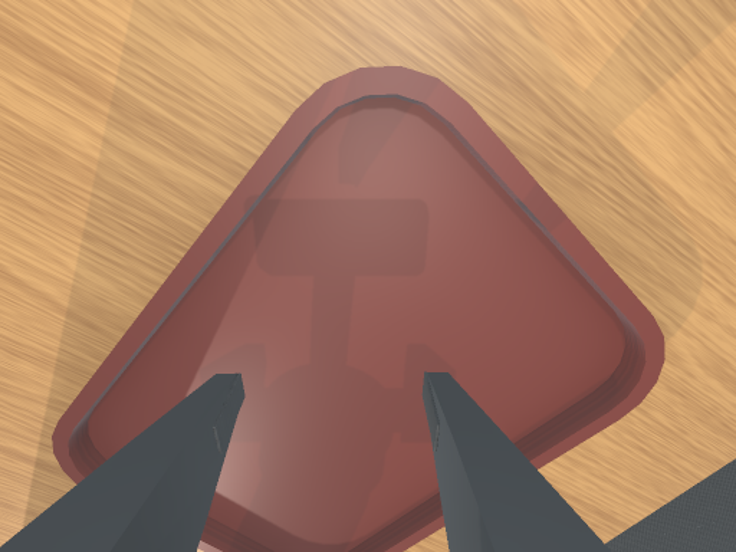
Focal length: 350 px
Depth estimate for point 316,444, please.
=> 18.5 cm
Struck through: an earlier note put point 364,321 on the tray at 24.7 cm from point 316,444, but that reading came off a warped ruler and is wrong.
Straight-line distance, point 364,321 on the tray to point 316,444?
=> 8 cm
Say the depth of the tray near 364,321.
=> 15.4 cm
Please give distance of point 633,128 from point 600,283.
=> 5.7 cm
